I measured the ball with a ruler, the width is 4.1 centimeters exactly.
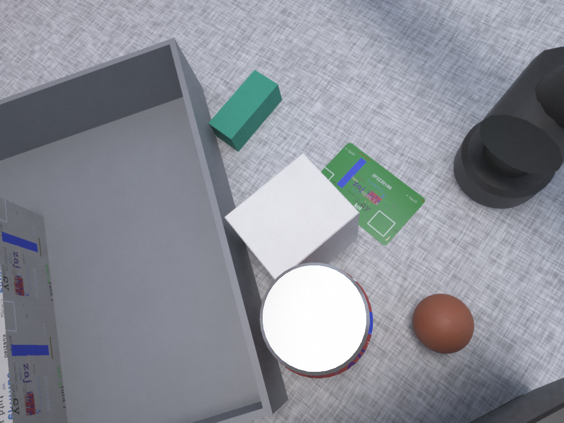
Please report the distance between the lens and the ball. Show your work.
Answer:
True size ≈ 4.1 cm (as stated)
Endpoints: (412, 323), (473, 323)
Size in the image = 473 − 412 = 61 px
Focal length ≈ 430 px
Depth = focal length × true size ÷ size in the image = 430 × 4.1 ÷ 61 = 28.9 cm
